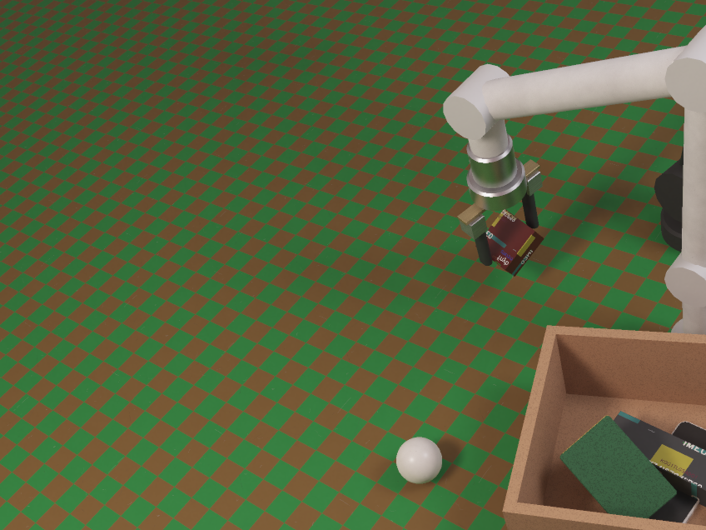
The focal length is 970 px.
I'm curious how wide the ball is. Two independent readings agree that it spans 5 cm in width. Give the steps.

Actual size = 5.0 cm (given)
No estimate is needed, so the answer is 5.0 cm.
